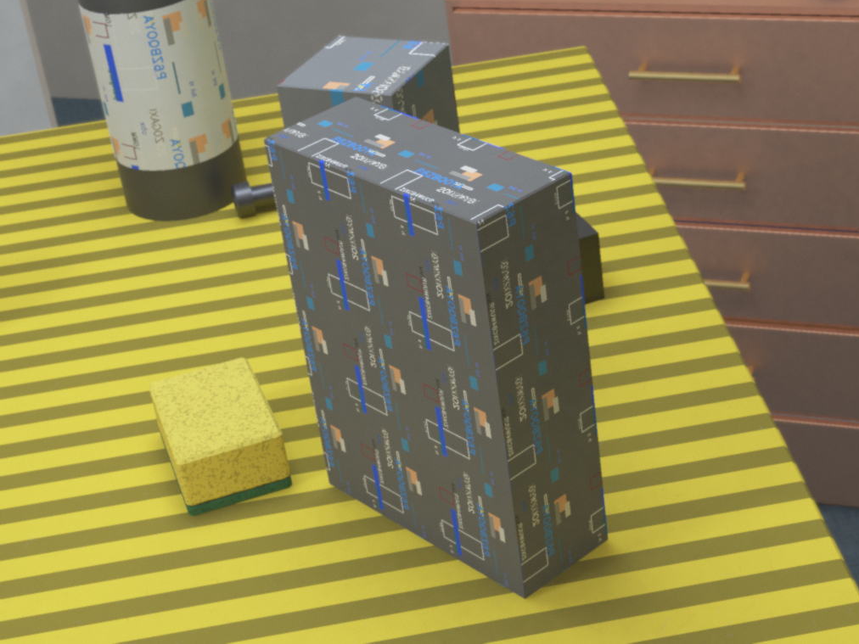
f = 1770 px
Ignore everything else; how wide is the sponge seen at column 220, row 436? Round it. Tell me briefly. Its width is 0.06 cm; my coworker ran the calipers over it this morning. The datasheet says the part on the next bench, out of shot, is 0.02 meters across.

0.06 cm can't be right. It looks like about 0.06 meters.

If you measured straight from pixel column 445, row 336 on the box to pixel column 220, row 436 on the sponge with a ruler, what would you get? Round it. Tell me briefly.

approx 0.19 meters

